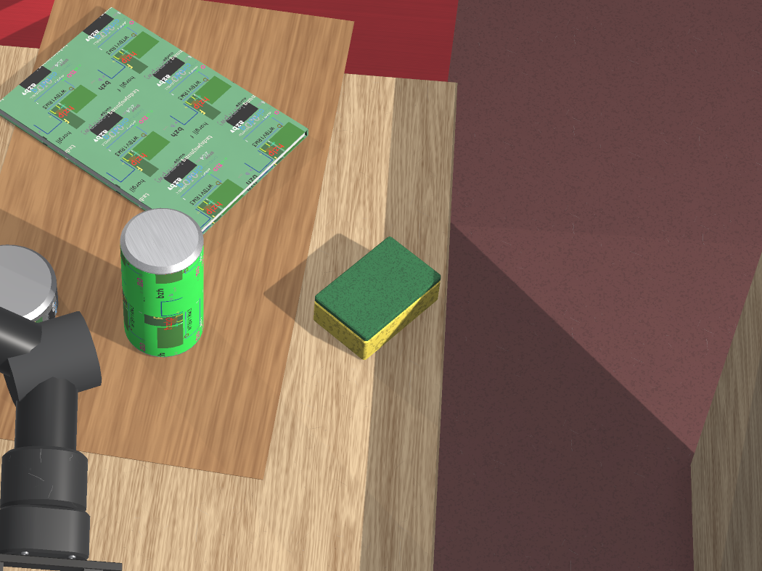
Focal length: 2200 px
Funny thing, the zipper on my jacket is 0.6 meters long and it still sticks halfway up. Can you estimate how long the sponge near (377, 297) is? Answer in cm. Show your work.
Distance from the camera ≈ 182.7 cm
Edges: (331, 334), (421, 259)
Size in the image = √((421 − 331)² + (334 − 259)²) = 117 px
True size = distance from the camera × size in the image / focal length = 182.7 × 117 / 2200 = 9.7 cm
